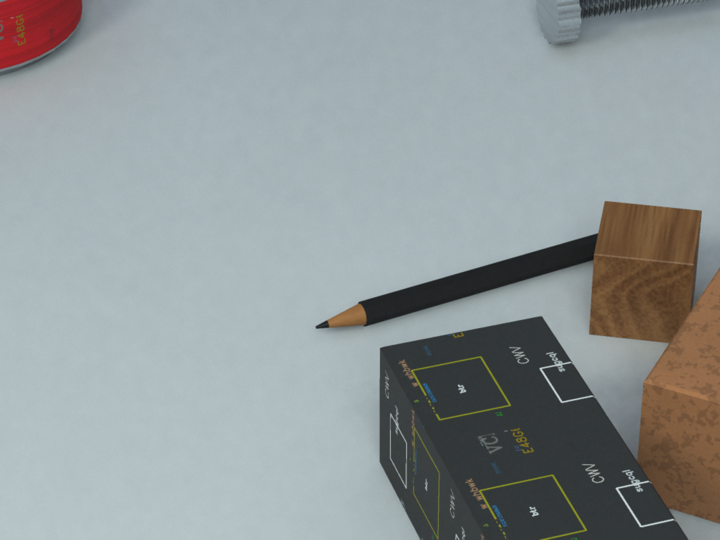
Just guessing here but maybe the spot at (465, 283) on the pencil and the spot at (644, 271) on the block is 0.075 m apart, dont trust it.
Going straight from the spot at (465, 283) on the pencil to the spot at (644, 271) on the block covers 0.057 m.
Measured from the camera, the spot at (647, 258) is 0.713 m away.
